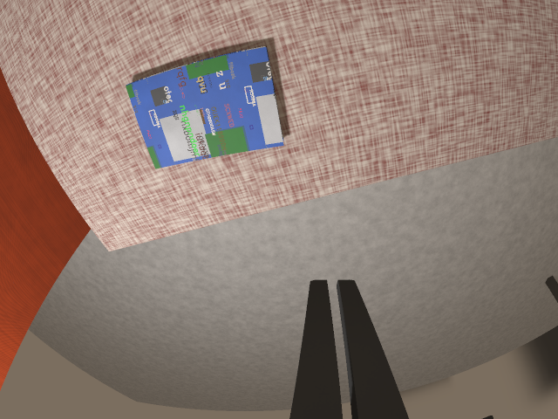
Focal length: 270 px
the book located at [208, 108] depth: 30 cm.
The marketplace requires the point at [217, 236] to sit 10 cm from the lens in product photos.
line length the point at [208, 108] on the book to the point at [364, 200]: 109 cm.
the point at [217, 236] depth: 141 cm.
